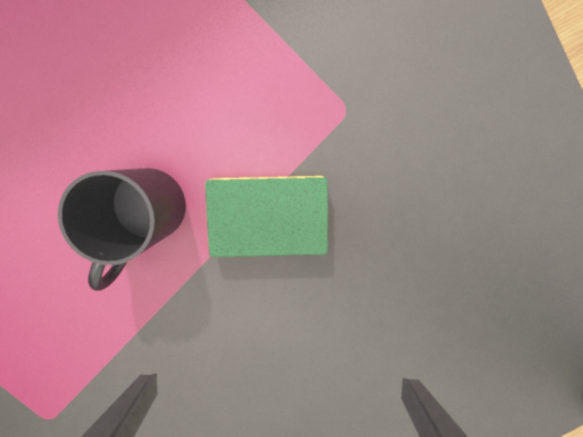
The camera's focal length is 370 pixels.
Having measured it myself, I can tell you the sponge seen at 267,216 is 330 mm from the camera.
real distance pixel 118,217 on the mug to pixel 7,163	114 mm
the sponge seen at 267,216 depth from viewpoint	330 mm
